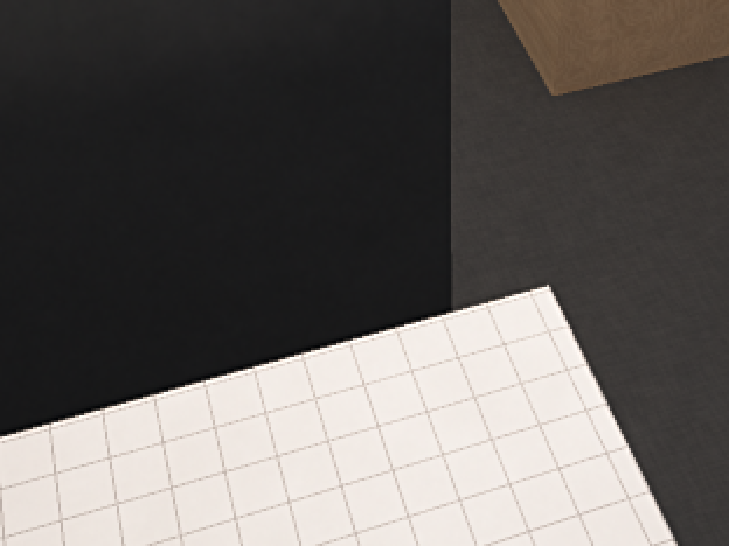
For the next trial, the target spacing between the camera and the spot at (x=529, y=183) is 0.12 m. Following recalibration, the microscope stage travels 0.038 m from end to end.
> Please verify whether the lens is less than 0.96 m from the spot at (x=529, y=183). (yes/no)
no
